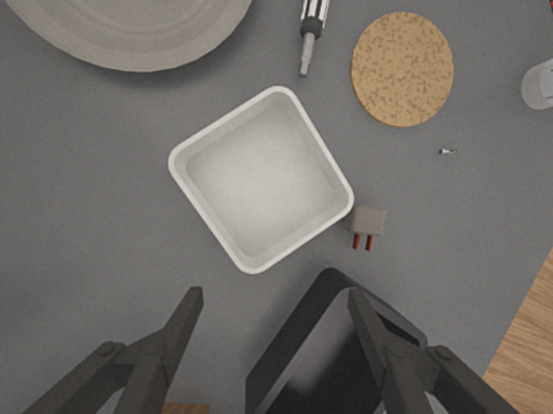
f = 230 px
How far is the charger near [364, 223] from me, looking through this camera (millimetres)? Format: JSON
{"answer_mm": 201}
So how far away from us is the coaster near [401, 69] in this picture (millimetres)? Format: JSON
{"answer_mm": 216}
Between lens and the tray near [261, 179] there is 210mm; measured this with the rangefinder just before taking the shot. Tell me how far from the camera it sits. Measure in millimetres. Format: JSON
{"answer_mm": 210}
